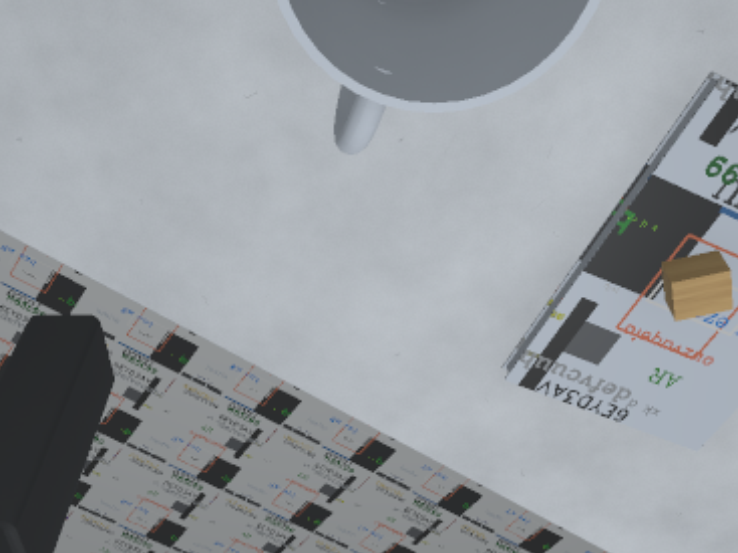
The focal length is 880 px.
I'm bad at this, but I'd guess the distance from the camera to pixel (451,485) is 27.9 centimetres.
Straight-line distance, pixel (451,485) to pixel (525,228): 110.4 centimetres.
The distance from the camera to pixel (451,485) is 144.6 centimetres.
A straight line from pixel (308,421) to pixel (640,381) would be 96.7 centimetres long.
